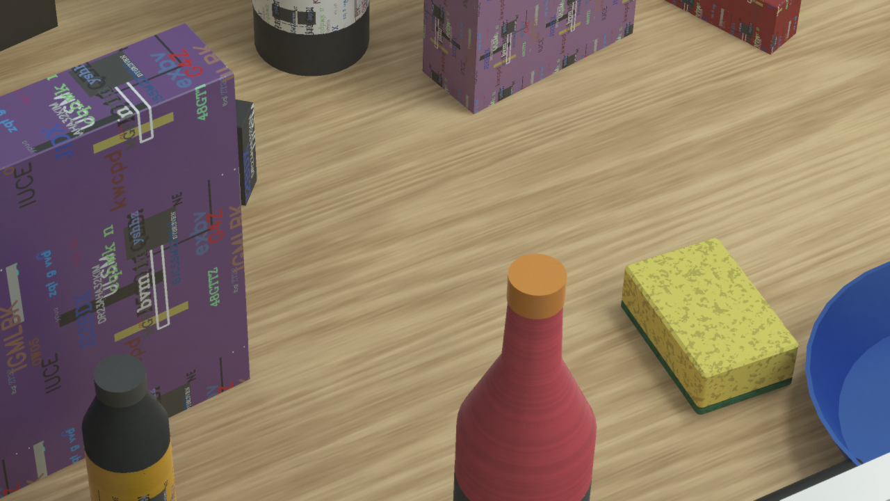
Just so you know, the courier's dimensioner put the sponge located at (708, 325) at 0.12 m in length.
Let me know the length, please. 0.12 m.
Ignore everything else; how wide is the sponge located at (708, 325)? 0.08 m.
